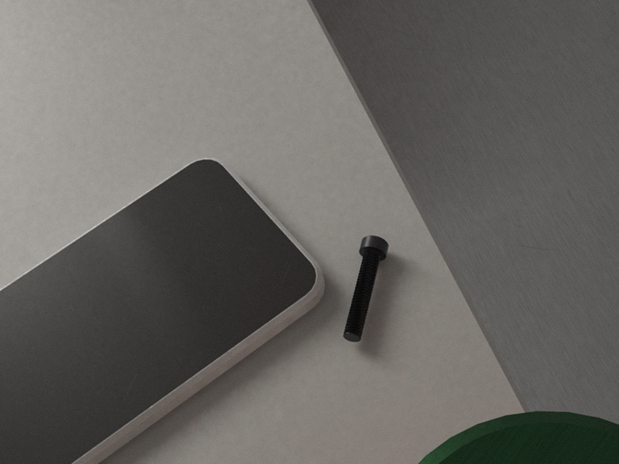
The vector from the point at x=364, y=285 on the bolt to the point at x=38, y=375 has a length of 11.1 cm.
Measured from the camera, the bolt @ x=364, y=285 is 35.3 cm away.
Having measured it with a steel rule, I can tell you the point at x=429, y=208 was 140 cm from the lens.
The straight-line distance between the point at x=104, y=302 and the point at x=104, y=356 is 1.9 cm.
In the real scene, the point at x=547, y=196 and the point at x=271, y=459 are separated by 112.2 cm, point to point.
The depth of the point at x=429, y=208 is 140 cm.
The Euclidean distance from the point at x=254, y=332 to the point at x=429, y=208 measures 108.9 cm.
